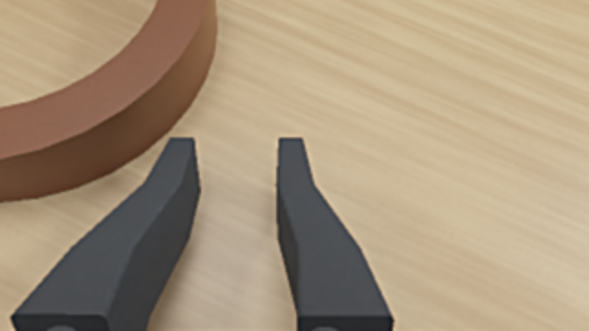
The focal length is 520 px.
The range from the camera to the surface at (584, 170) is 0.136 m.
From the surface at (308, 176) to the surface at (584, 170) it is 0.08 m.
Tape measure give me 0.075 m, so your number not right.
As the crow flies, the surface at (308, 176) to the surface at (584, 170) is 0.075 m.
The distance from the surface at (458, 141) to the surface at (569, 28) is 0.053 m.
